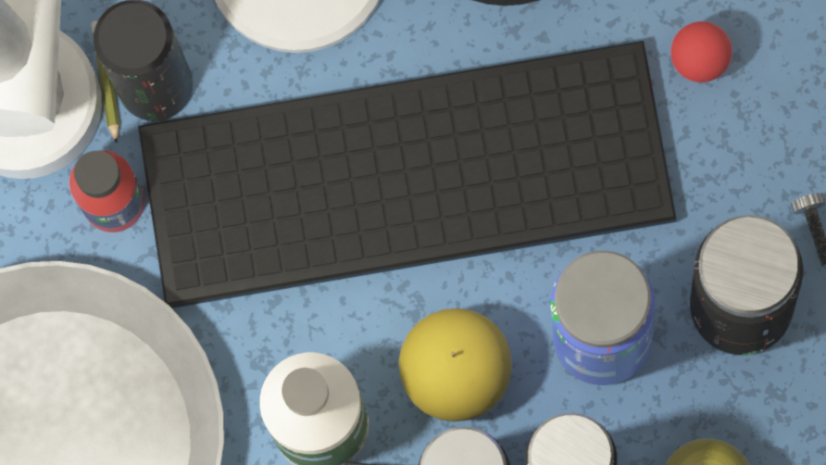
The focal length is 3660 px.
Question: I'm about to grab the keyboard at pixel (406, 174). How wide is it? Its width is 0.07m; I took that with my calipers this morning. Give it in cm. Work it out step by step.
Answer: Real size ≈ 7.0 cm (from the question)
Answer: 7.0 cm
